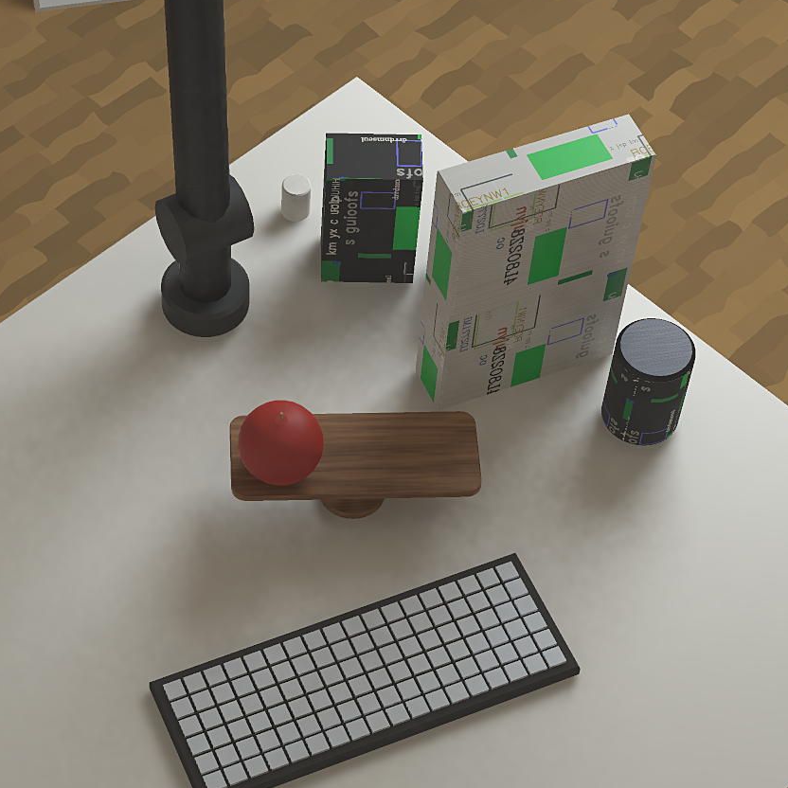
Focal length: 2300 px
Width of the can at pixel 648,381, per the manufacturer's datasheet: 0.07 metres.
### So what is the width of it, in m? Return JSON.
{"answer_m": 0.07}

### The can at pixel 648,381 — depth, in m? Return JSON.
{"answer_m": 2.06}

